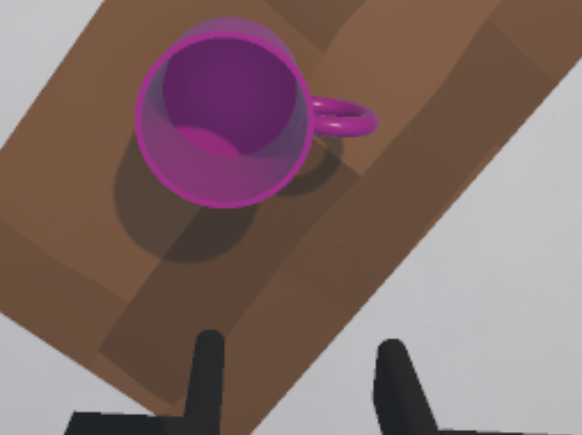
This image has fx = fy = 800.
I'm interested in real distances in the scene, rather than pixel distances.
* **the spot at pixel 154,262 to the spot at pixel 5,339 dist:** 111 millimeters.
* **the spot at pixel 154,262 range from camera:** 490 millimeters.
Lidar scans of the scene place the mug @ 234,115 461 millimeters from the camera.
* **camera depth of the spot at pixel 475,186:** 487 millimeters.
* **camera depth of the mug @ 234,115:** 461 millimeters.
